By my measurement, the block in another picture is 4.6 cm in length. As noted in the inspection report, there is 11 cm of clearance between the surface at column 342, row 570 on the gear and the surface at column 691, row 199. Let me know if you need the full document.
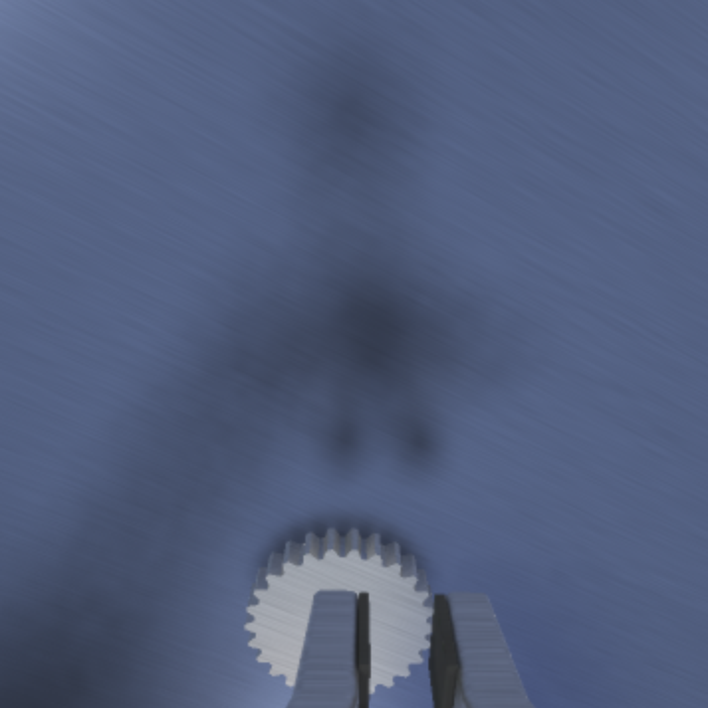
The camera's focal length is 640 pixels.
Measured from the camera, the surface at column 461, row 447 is 15 cm away.
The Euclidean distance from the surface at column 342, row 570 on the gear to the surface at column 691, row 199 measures 11 cm.
